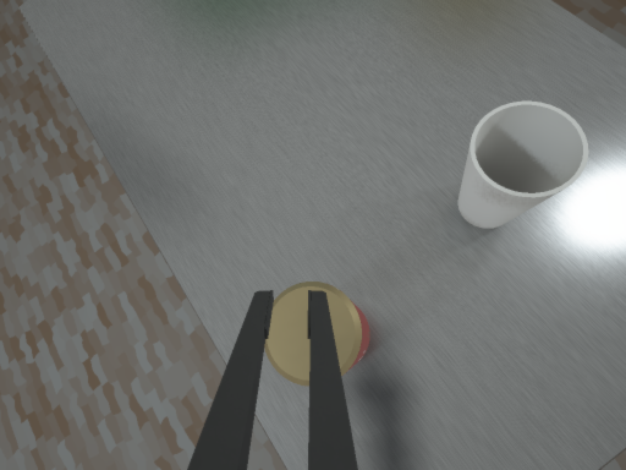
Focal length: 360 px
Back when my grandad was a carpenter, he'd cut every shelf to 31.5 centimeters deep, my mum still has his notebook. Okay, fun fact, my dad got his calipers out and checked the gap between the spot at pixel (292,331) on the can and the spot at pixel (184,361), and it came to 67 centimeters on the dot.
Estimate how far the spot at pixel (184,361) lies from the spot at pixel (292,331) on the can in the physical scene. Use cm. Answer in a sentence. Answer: Measured in 3D, the distance from the spot at pixel (292,331) on the can to the spot at pixel (184,361) is 67 centimeters.
